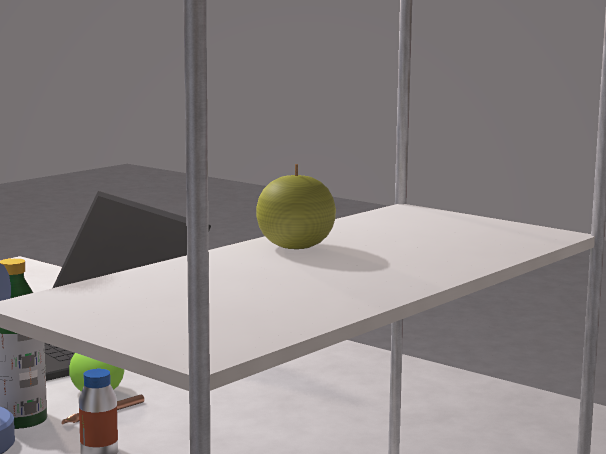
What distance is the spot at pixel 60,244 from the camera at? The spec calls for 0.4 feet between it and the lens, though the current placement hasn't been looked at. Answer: 17.6 feet
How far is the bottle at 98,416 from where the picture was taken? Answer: 4.3 feet
